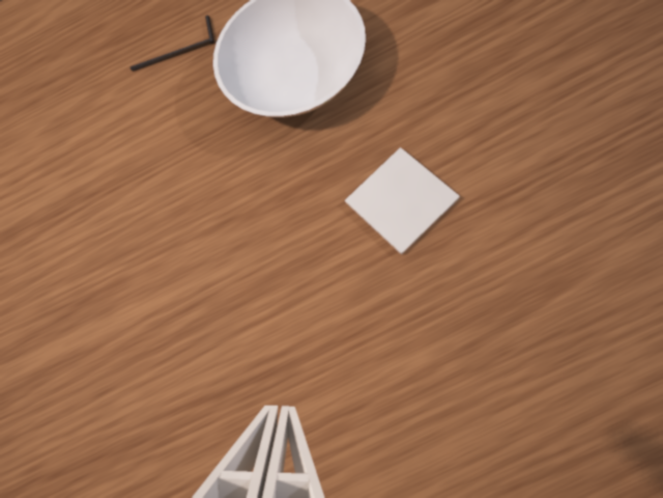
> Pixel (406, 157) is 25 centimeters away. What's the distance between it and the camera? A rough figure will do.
25 centimeters
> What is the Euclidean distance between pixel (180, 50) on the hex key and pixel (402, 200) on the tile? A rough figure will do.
20 centimeters
